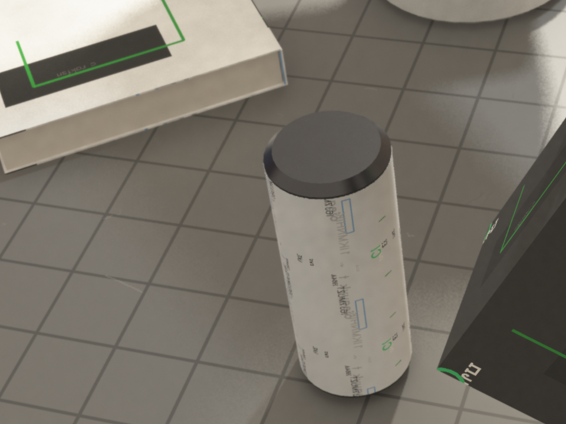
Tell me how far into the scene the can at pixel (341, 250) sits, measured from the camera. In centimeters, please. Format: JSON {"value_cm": 60.7}
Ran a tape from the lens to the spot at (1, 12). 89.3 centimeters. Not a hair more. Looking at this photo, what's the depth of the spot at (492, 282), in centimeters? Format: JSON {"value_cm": 44.4}
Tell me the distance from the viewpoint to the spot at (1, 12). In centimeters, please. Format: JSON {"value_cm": 89.3}
